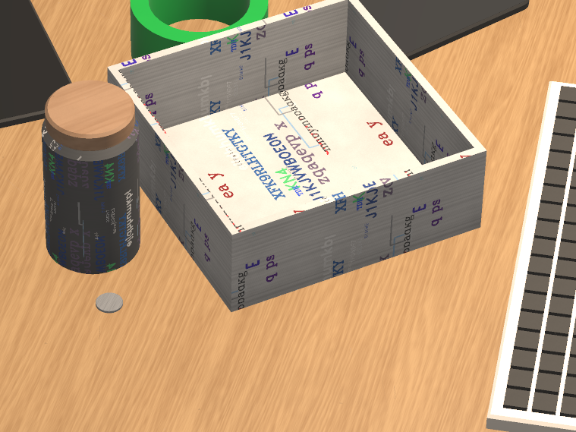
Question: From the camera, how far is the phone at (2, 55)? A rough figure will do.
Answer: 2.4 m

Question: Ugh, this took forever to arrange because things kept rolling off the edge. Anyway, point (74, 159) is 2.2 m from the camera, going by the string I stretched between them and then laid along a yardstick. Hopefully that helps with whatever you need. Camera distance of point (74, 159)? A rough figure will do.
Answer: 2.2 m

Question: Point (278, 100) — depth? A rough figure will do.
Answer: 2.4 m

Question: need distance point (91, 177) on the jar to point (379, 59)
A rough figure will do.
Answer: 0.3 m

